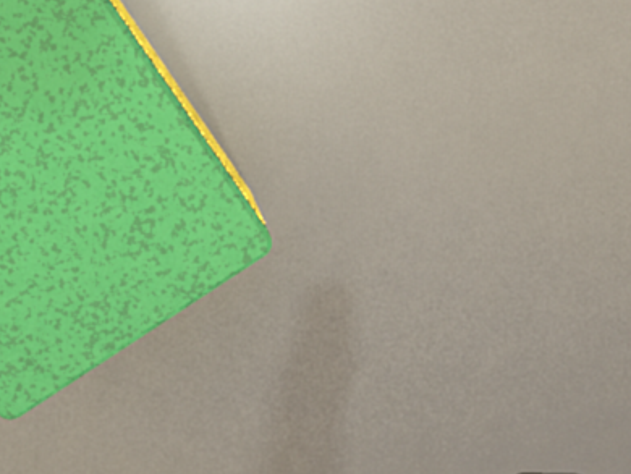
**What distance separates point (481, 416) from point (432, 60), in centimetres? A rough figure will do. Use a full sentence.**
Taking depth into account, point (481, 416) and point (432, 60) are 8 centimeters apart.

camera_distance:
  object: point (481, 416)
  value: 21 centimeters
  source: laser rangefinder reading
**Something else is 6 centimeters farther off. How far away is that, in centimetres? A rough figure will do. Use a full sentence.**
Going by the figure you gave, it's 27 centimeters.

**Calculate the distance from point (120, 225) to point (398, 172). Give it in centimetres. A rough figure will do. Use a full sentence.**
A straight line from point (120, 225) to point (398, 172) would be 6 centimeters long.

